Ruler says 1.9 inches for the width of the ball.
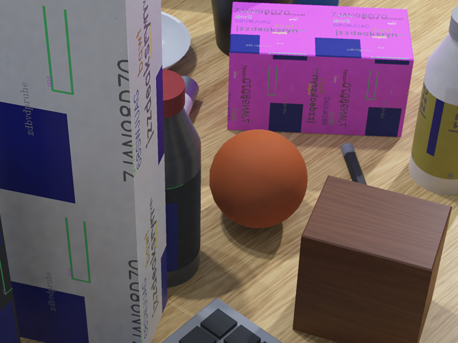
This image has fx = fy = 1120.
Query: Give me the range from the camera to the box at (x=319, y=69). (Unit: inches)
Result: 23.4 inches.
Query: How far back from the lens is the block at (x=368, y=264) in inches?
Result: 18.7 inches.
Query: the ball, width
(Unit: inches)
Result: 1.9 inches.
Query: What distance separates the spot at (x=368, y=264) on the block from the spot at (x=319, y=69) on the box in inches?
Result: 6 inches.
